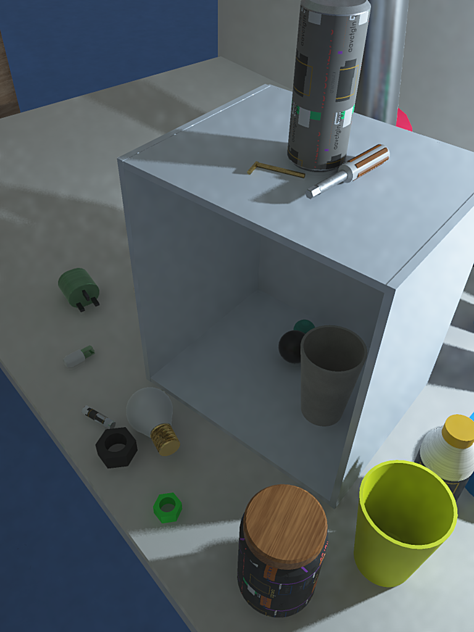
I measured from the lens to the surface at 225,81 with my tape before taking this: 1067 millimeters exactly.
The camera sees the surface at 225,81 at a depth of 1067 millimeters.
